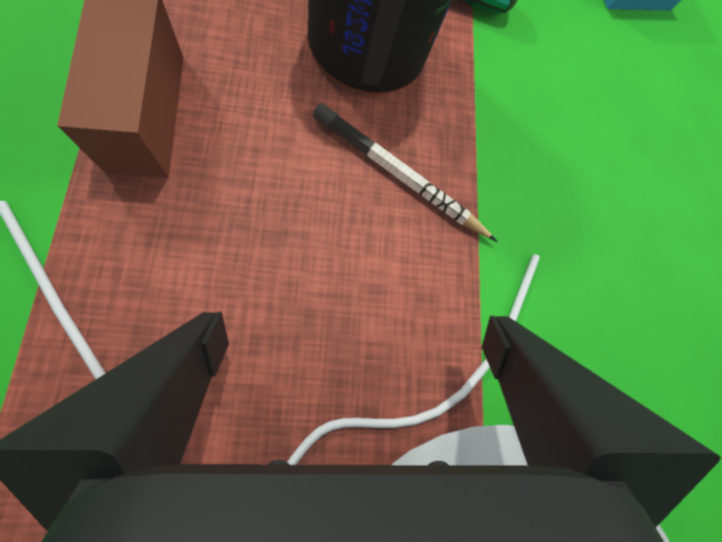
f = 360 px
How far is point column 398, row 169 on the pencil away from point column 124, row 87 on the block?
0.13 m
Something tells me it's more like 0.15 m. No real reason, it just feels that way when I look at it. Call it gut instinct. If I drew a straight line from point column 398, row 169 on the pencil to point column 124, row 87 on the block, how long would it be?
0.13 m
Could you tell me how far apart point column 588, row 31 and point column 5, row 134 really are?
0.366 m
